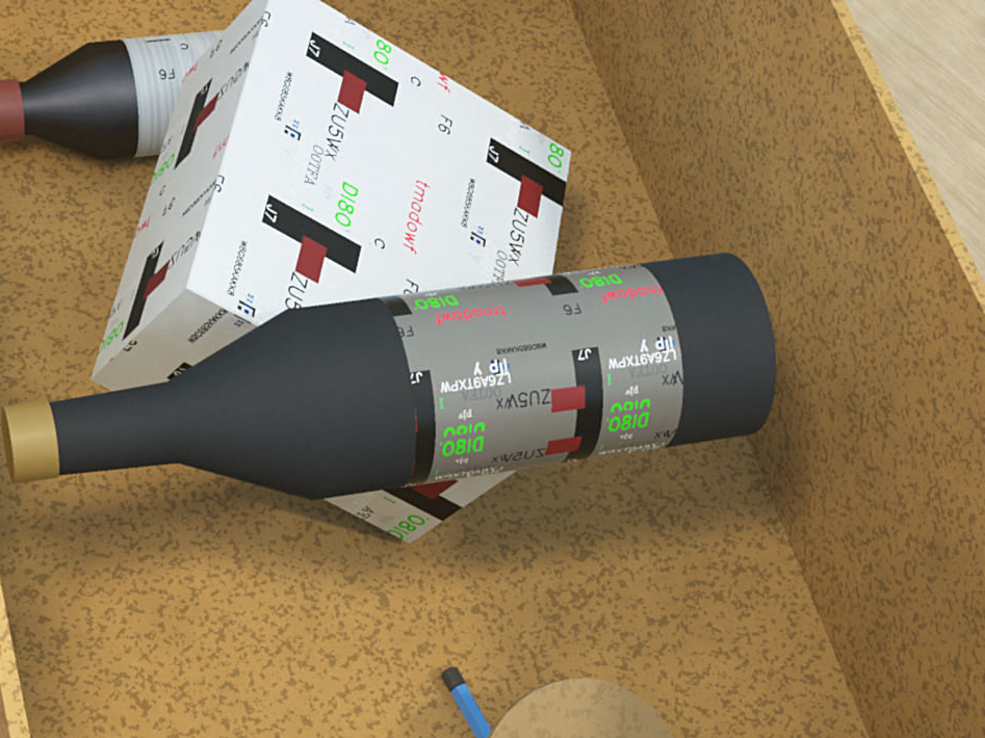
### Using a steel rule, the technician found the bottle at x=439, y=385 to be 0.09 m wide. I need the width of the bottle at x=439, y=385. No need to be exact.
0.09 m.

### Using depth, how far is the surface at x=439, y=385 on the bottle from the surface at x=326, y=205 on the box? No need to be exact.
0.16 m.

